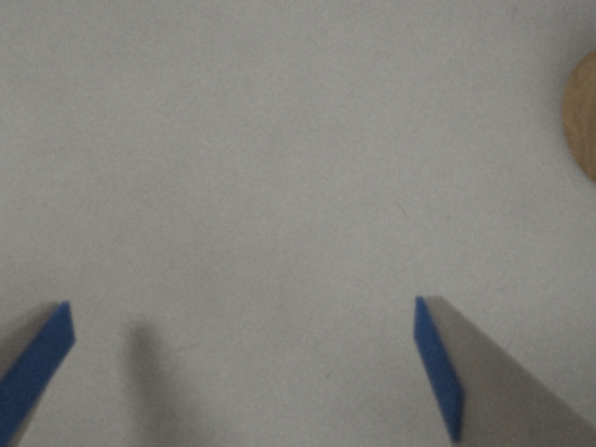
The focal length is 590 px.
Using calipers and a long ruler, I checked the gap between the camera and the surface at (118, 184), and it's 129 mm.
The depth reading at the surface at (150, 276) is 129 mm.
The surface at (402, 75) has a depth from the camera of 147 mm.
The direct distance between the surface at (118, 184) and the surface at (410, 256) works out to 71 mm.
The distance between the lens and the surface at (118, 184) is 129 mm.
